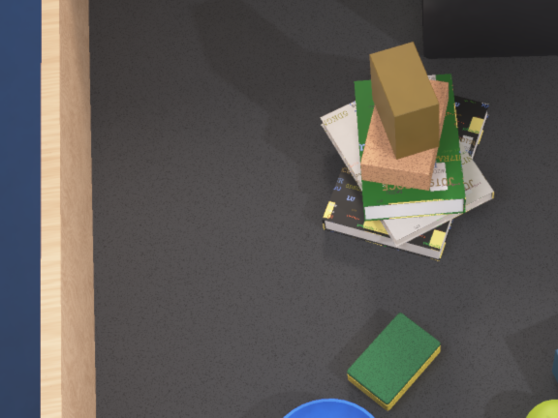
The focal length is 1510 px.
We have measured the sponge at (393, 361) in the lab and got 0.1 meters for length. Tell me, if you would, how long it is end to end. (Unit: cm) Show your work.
True span = 10.0 cm, as given
So the length is 10.0 cm.
